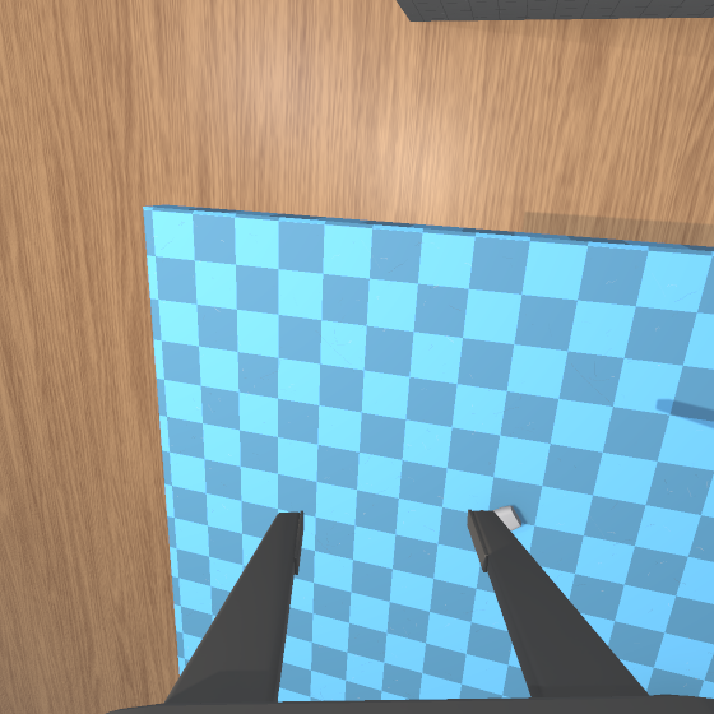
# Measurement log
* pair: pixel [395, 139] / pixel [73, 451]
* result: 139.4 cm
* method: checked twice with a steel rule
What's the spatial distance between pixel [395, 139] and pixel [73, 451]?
139.4 cm

